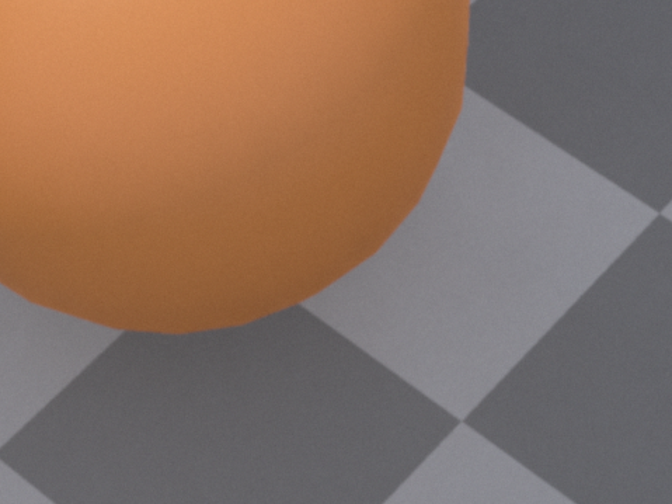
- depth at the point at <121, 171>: 26.9 cm
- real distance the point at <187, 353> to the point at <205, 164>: 5 cm
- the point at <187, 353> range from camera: 31.4 cm
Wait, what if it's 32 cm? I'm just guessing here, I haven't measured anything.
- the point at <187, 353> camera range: 31.4 cm
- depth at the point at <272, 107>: 26.9 cm
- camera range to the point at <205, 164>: 26.9 cm
